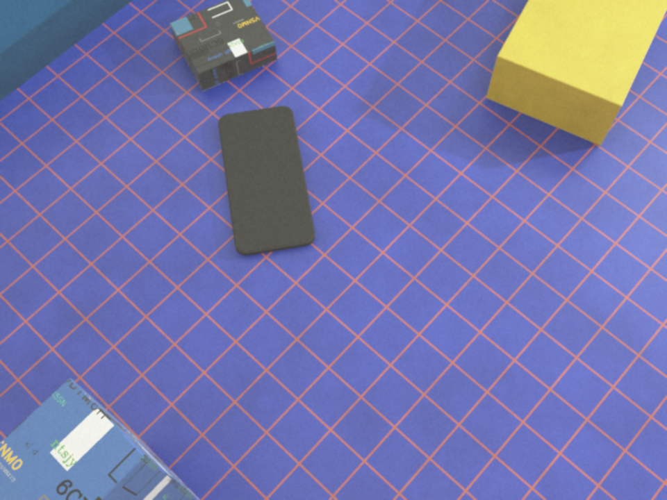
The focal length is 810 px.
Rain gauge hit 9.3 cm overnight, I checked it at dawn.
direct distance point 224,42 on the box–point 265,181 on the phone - 15.5 cm
